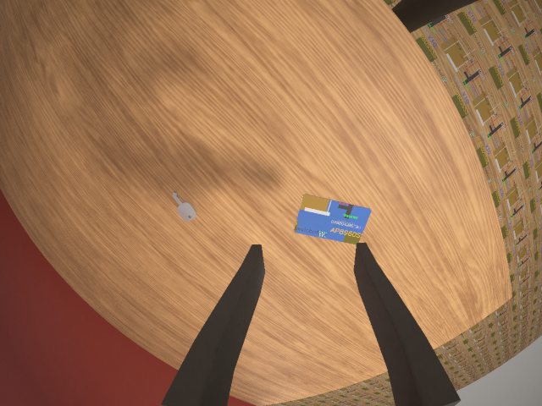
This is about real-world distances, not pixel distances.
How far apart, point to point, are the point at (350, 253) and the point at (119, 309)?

53.1 centimeters

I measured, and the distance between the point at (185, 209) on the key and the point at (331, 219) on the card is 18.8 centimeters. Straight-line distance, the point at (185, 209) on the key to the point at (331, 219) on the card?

18.8 centimeters

